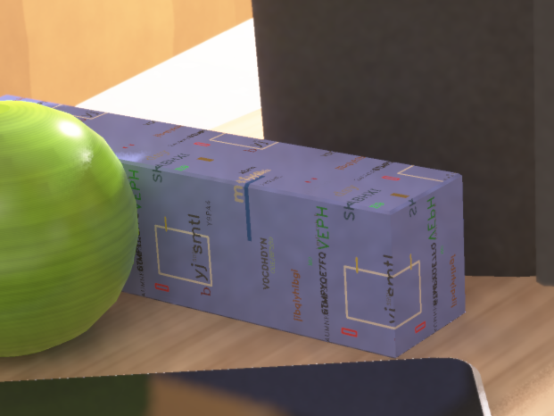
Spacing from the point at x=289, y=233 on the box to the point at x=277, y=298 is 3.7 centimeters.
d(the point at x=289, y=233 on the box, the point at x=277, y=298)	3.7 centimeters
